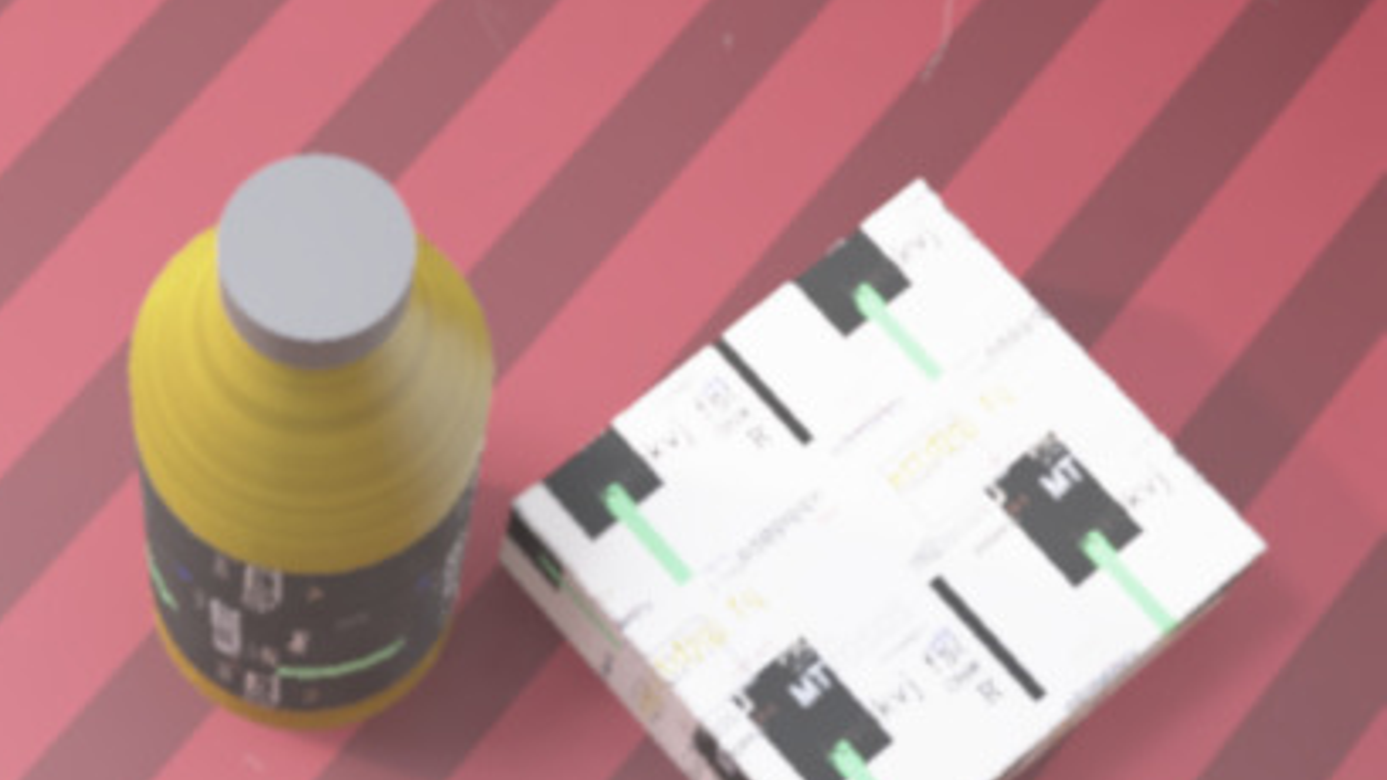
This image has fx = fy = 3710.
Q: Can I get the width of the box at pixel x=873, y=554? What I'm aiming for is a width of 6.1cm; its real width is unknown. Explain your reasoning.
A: Depth ≈ 70.3 cm
Edge pixels: (651, 735), (1089, 360)
Size in pixels = √((1089 − 651)² + (735 − 360)²) = 577 px
True size = depth × size in pixels ÷ focal length = 70.3 × 577 ÷ 3710 = 10.9 cm
